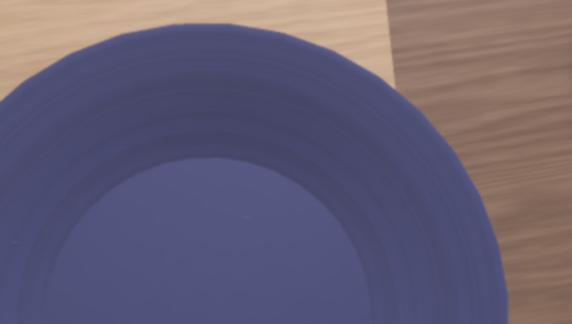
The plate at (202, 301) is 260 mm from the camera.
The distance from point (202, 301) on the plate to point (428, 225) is 100 mm.
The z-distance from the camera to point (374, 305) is 268 mm.
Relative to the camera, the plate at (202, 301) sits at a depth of 260 mm.
